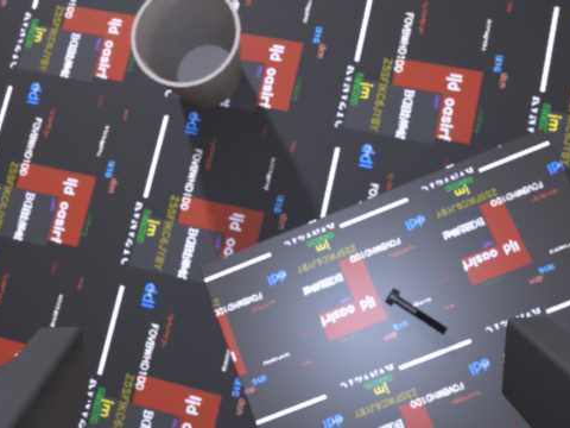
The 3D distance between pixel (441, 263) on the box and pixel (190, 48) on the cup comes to 280 millimeters.
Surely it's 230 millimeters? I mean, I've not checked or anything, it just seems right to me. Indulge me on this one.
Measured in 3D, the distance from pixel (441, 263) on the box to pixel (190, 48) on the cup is 280 millimeters.
